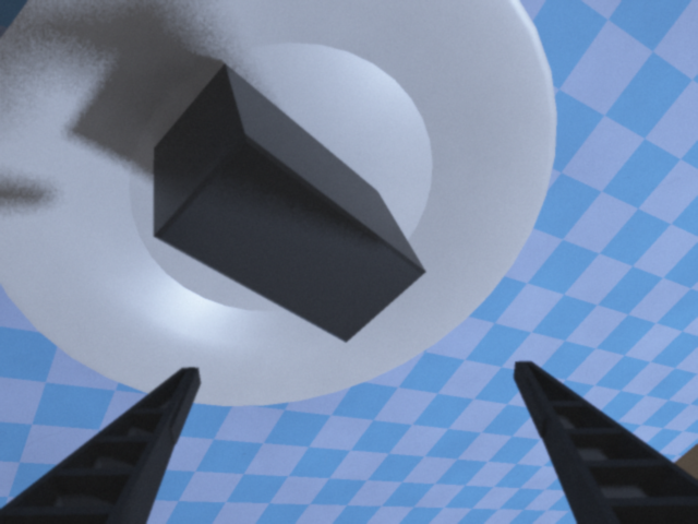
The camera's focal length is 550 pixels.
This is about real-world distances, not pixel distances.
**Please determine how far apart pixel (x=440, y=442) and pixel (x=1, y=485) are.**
~24 centimetres

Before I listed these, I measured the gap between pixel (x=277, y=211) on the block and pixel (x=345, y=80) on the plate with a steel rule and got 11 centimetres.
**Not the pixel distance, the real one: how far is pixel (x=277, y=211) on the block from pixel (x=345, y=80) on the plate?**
11 centimetres

